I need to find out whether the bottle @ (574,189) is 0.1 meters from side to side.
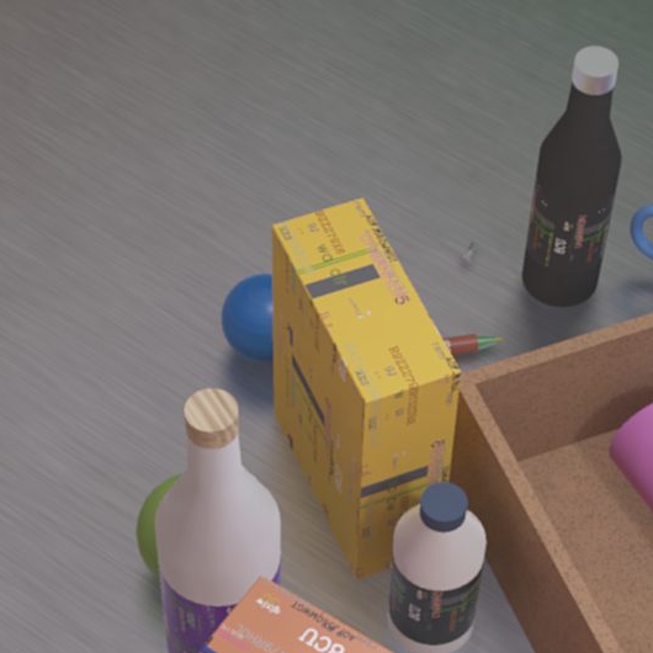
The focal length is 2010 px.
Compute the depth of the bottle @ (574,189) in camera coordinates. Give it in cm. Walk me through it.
Physical size ≈ 5.8 cm
Edge pixels: (537, 169), (616, 184)
Apparent size = √((616 − 537)² + (184 − 169)²) = 80 px
Distance = focal length × physical size / apparent size = 2010 × 5.8 / 80 = 145.7 cm
